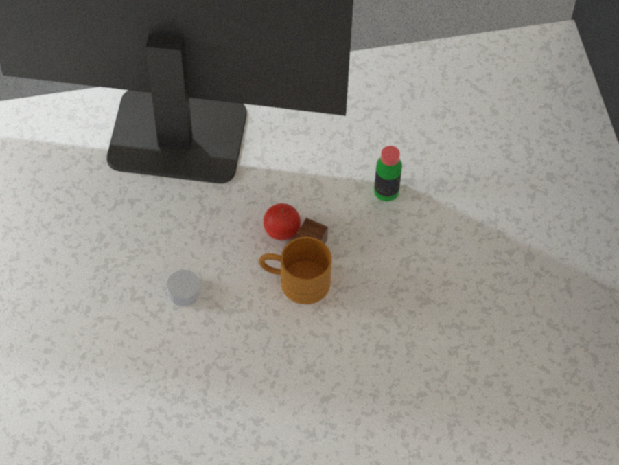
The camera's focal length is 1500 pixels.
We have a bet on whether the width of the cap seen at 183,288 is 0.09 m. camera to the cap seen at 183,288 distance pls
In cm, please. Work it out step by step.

Actual span ≈ 5.1 cm
Endpoints: (168, 290), (199, 285)
Span in pixels = √((199 - 168)² + (290 - 285)²) = 31 px
Distance = focal length · actual span / span in pixels = 1500 · 5.1 / 31 = 246.8 cm
